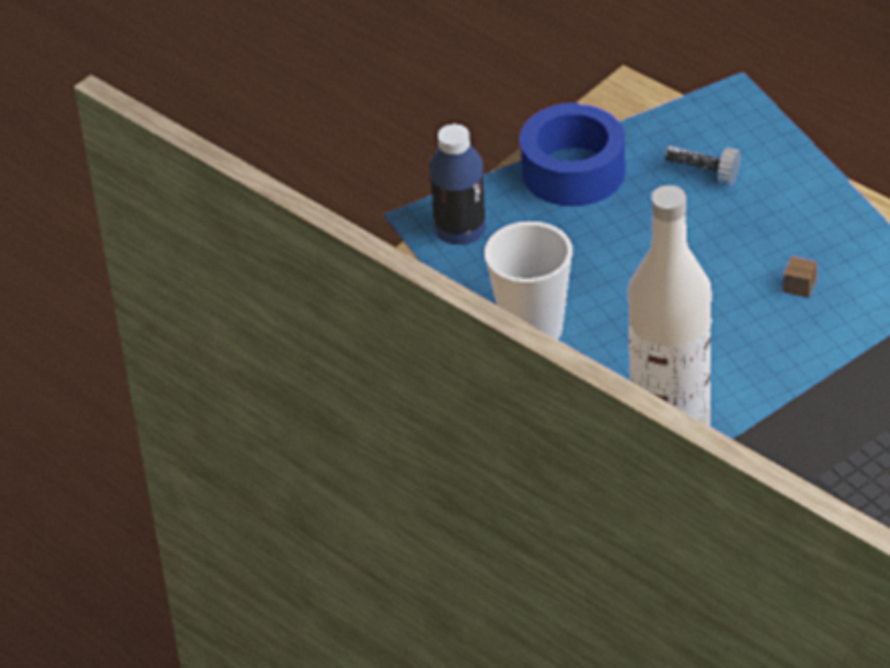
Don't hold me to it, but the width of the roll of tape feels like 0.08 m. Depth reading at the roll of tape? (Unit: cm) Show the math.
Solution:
Real size ≈ 10.5 cm
Opposite edges: (522, 154), (624, 154)
Apparent size = 624 - 522 = 102 px
Focal length ≈ 2940 px
Distance from the camera = focal length · real size / apparent size = 2940 · 10.5 / 102 = 302.6 cm
